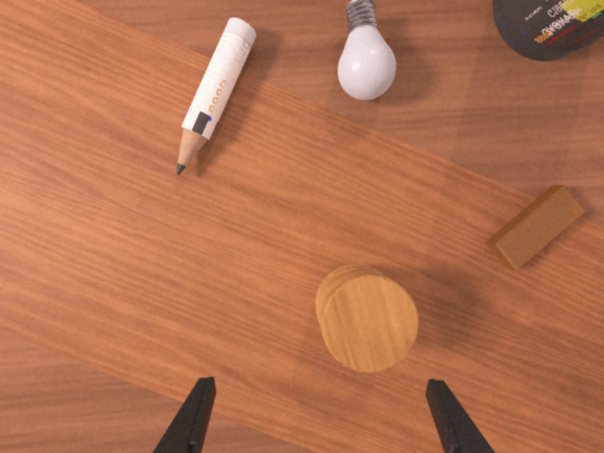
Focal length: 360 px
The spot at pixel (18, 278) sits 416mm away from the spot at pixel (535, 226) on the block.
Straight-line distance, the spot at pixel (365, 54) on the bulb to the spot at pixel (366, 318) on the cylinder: 183mm.
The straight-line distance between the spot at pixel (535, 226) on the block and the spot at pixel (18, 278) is 416mm.
